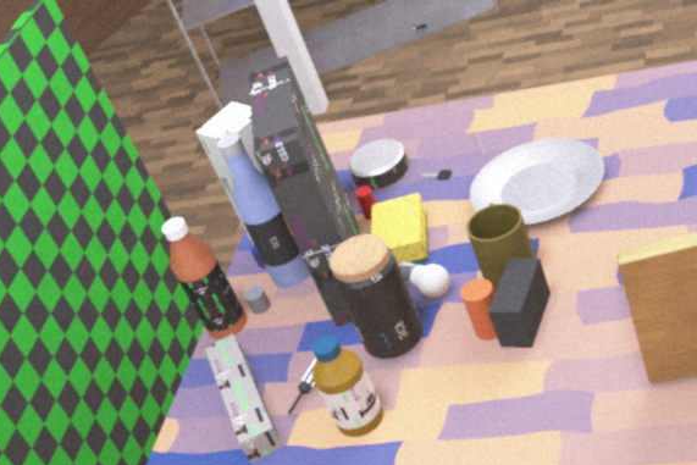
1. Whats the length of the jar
0.5 feet
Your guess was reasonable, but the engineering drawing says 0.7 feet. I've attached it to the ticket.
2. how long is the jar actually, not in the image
0.7 feet
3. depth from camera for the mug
6.4 feet
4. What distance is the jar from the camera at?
6.2 feet
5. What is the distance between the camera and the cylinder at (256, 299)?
7.2 feet
